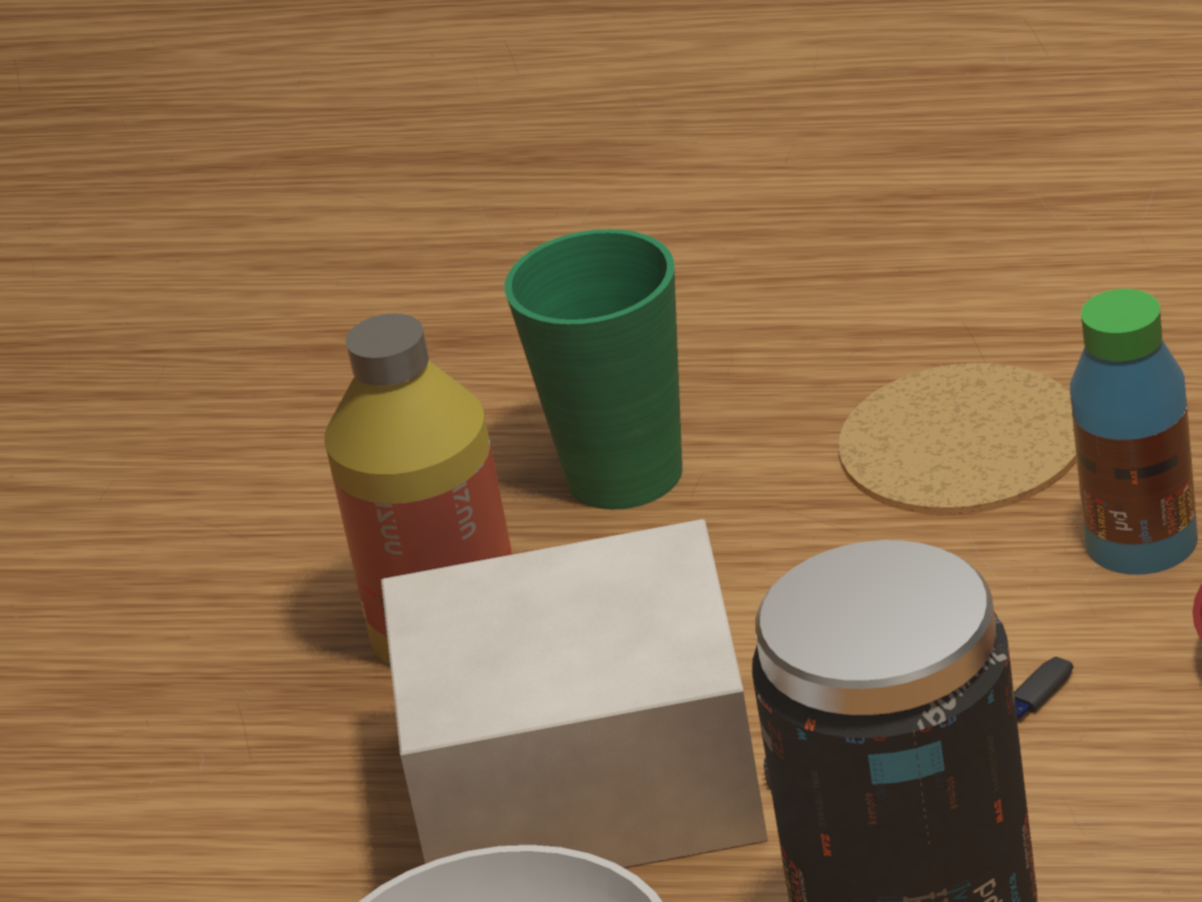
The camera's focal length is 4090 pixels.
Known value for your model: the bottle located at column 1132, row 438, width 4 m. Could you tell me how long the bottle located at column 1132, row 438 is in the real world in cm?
12 centimetres

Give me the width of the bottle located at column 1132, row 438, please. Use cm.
I think there's been a mix-up: it looks like 4 centimetres, not 4 m.

